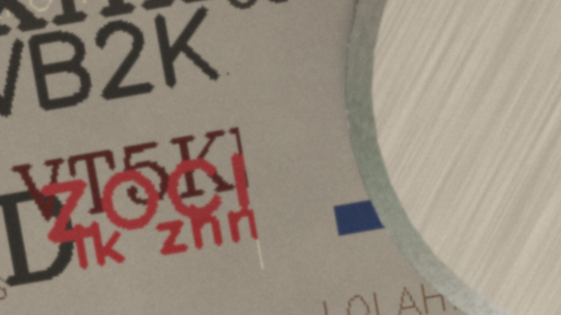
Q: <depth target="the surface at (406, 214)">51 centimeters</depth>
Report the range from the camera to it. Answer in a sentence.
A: You said it's 51 centimeters.
